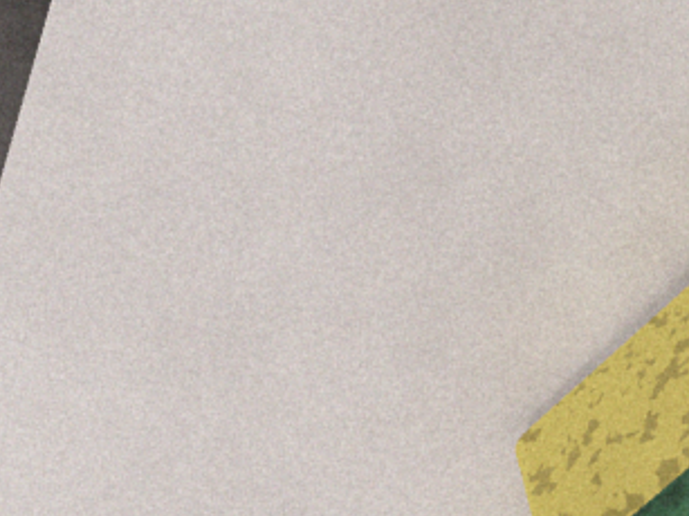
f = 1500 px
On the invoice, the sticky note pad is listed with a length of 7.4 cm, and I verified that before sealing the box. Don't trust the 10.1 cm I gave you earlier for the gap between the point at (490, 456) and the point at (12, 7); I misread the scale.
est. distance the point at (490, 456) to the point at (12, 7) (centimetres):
8.2
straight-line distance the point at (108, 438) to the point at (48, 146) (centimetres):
4.1
